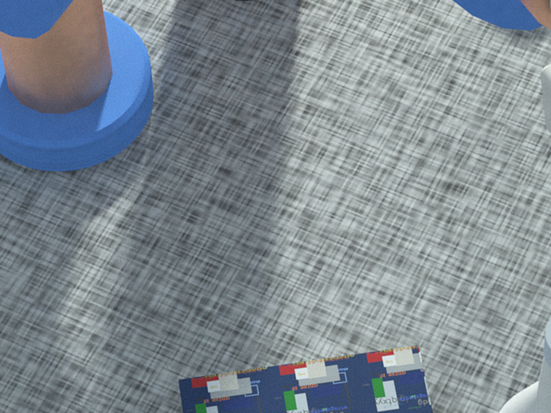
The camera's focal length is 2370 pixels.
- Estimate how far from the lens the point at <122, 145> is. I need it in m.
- That's 1.65 m.
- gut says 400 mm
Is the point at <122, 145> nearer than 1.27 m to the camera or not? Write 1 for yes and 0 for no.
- 0
